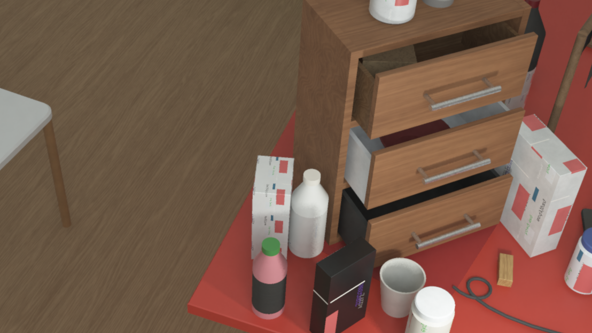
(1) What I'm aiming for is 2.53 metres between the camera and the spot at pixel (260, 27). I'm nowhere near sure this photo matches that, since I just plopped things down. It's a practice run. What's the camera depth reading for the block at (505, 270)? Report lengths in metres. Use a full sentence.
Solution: The distance from the camera to the block at (505, 270) is 1.57 metres.
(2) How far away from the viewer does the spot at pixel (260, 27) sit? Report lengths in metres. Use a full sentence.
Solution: Measured from the camera, the spot at pixel (260, 27) is 3.45 metres away.
